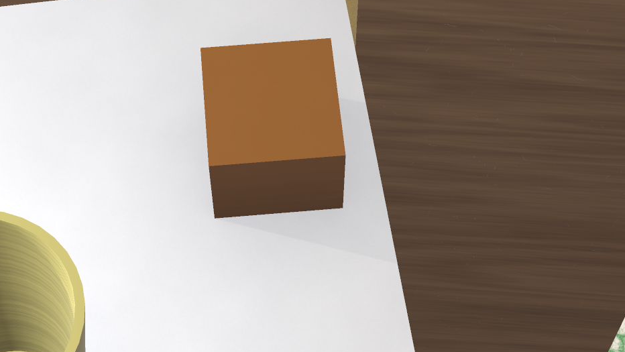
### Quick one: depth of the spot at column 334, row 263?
Roughly 0.513 m

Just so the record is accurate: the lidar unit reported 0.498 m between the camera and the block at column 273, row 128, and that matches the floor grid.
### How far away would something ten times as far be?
4.98 m

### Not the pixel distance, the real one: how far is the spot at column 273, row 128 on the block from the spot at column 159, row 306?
Roughly 0.077 m

